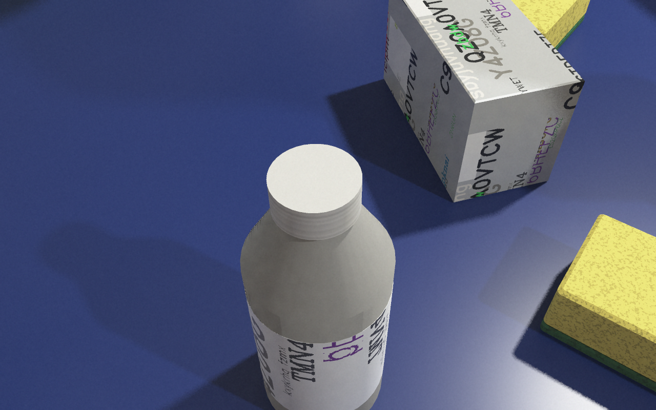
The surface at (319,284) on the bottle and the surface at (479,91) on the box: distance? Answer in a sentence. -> A straight line from the surface at (319,284) on the bottle to the surface at (479,91) on the box would be 16.1cm long.
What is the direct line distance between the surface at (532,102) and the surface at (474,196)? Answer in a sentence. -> Measured point to point, the surface at (532,102) and the surface at (474,196) are 6.9cm apart.
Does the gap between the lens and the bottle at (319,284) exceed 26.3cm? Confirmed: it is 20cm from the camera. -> no
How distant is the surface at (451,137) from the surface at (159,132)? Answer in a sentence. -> The 3D distance between the surface at (159,132) and the surface at (451,137) comes to 19.3cm.
